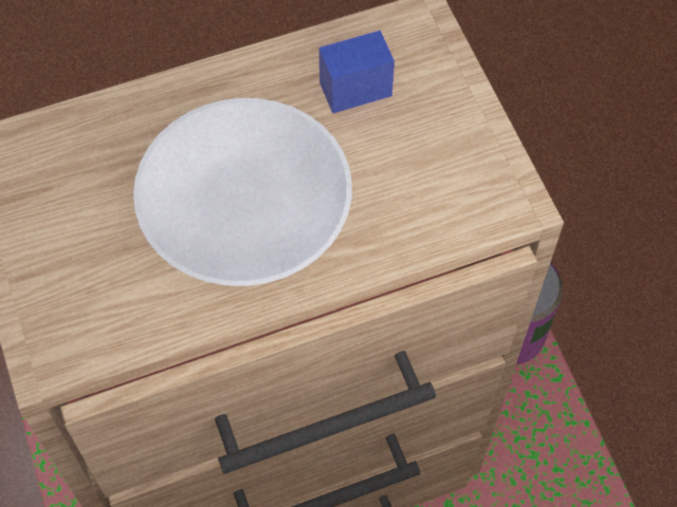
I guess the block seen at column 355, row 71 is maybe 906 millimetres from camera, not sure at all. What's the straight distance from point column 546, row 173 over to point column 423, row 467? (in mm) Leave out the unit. 1113
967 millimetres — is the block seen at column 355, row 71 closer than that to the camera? Yes
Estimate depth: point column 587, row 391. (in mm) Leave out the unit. 1889
